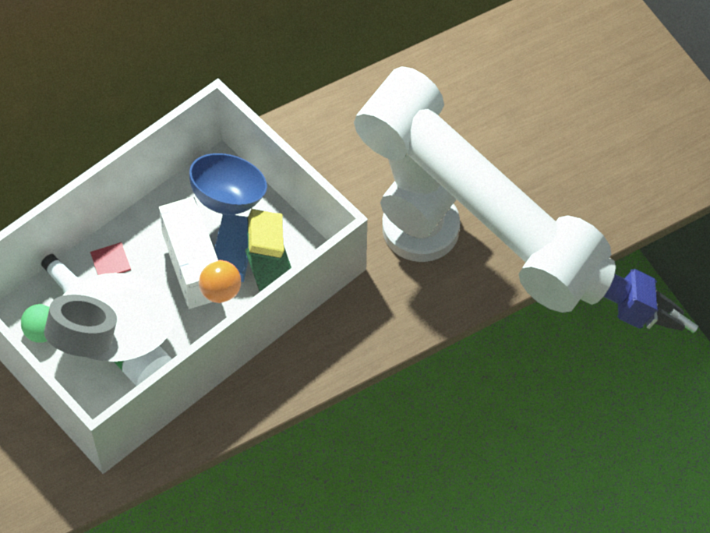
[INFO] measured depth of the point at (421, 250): 3.3 metres
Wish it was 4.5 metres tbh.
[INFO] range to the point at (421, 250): 3.3 metres
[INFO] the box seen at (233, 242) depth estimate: 3.3 metres
